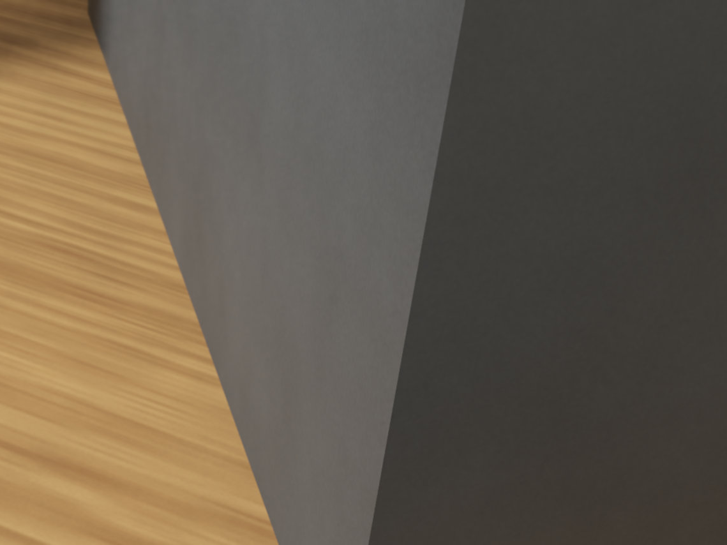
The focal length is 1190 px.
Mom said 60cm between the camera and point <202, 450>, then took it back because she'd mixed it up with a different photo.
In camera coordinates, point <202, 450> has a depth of 27.3cm.
